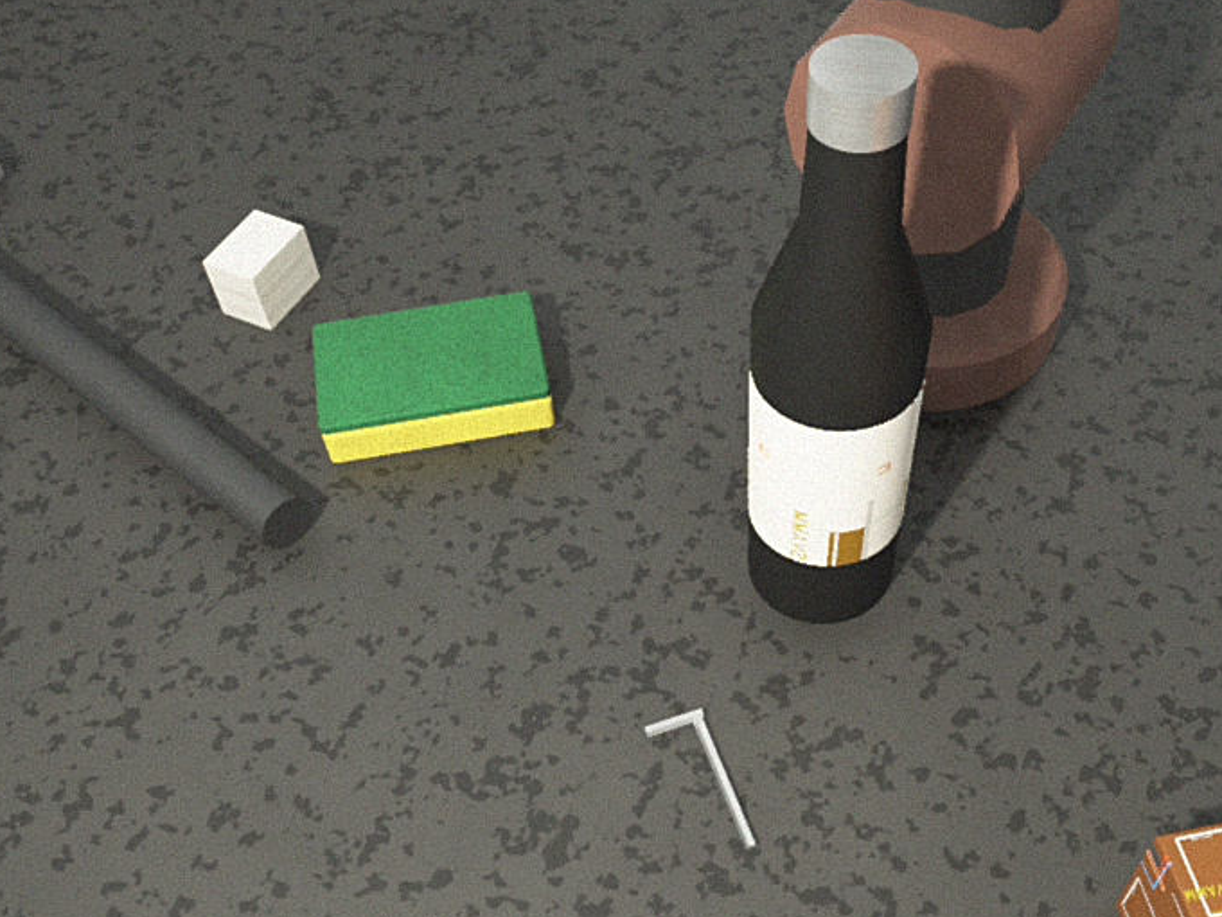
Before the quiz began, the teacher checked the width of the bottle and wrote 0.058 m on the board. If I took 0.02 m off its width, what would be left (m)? 0.038 m
